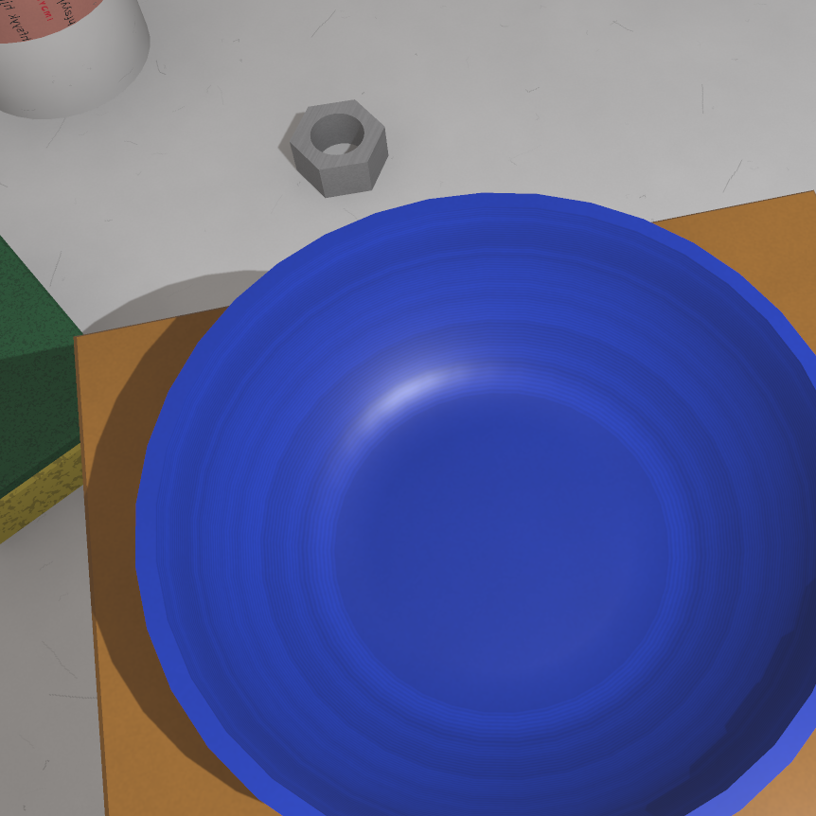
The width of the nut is 36 millimetres.
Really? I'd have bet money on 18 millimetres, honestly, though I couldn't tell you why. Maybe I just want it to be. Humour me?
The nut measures 36 millimetres across.
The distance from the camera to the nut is 392 millimetres.
